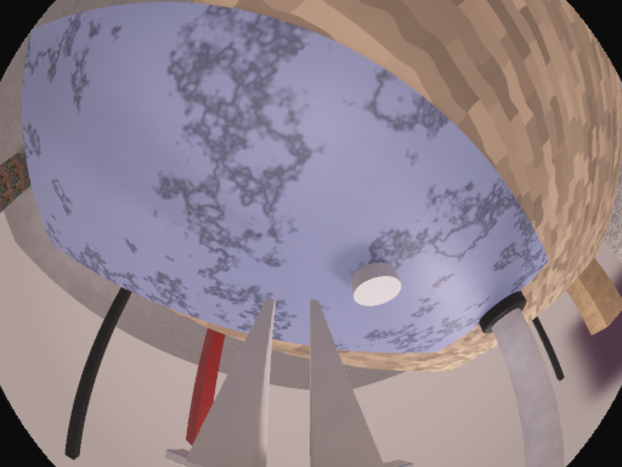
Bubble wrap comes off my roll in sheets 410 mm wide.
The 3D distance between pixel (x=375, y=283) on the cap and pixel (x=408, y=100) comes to 115 mm.
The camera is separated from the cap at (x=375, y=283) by 142 mm.
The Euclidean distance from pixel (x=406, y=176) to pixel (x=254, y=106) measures 86 mm.
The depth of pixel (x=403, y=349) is 274 mm.
